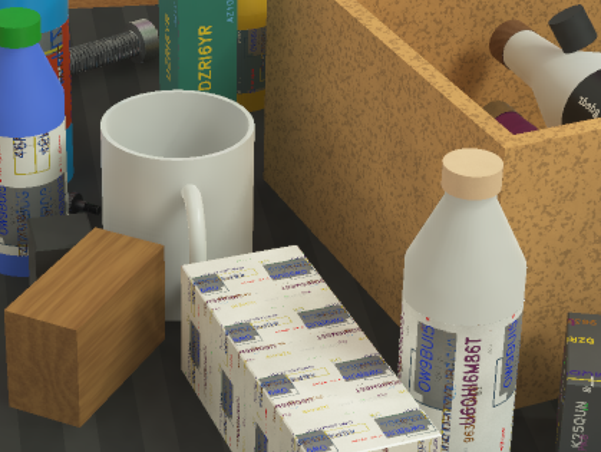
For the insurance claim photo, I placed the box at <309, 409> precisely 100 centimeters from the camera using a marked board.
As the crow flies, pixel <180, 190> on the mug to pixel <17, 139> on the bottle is 10.2 centimeters.
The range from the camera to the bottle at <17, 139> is 118 centimeters.
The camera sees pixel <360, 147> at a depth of 118.9 centimeters.
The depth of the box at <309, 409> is 100 centimeters.
